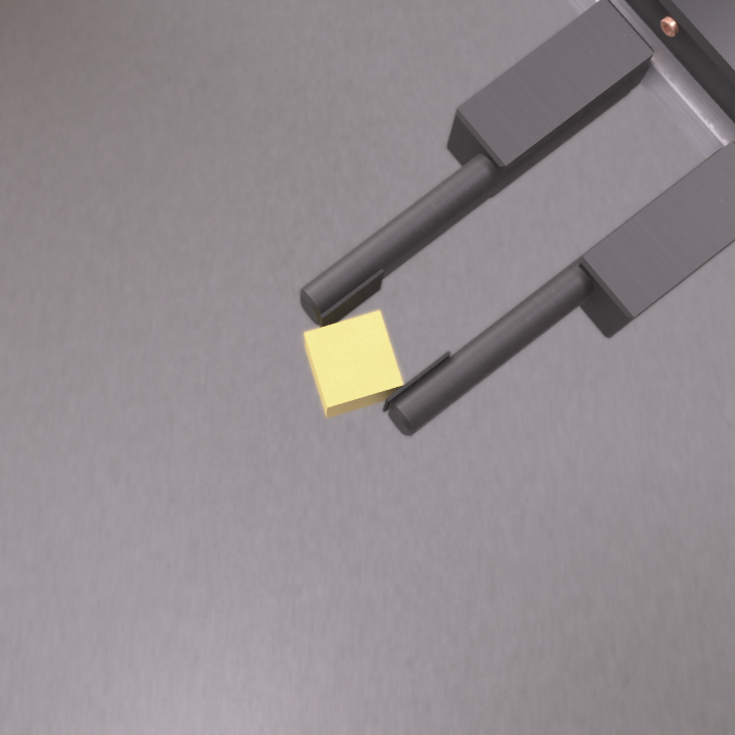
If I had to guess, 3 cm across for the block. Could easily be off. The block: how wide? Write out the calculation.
Depth ≈ 30.4 cm
Edges: (313, 376), (392, 352)
Size in pixels = sqrt((392 - 313)^2 + (376 - 352)^2) = 83 px
Focal length ≈ 1260 px
Physical size = depth * size in pixels / focal length = 30.4 * 83 / 1260 = 2.0 cm
